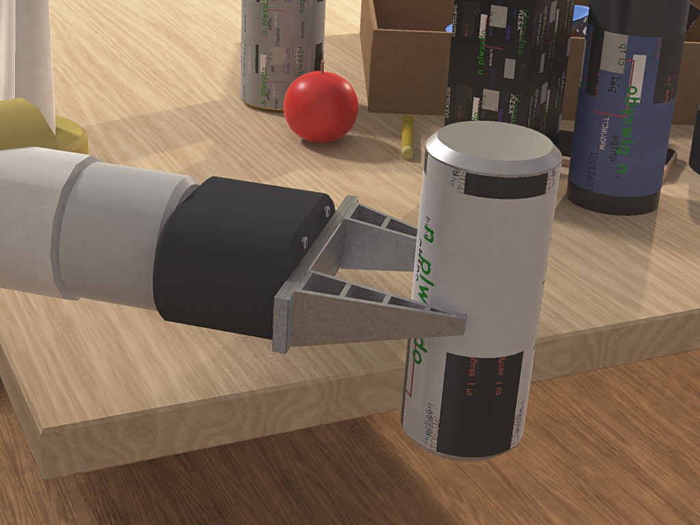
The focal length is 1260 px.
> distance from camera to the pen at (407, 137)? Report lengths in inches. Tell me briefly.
Approximately 40.8 inches.
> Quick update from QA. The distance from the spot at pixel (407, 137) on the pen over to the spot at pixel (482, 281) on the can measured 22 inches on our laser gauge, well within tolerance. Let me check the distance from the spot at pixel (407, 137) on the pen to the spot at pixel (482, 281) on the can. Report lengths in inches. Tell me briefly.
The answer is 22 inches.
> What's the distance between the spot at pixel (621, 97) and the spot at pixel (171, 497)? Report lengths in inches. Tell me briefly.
It comes to 42.4 inches.
